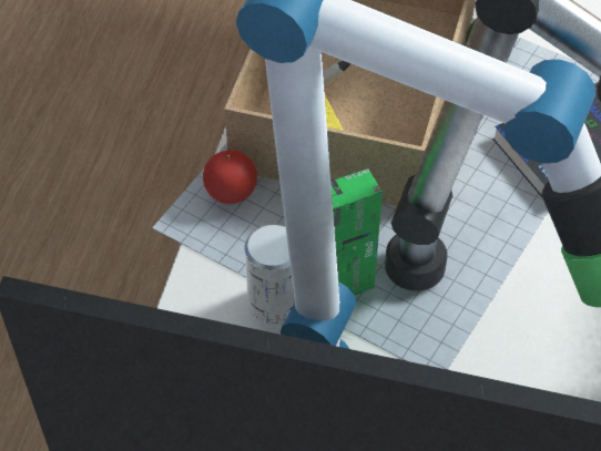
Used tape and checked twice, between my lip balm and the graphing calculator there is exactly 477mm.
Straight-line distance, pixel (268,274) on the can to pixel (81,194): 1415mm.
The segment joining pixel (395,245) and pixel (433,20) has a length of 445mm.
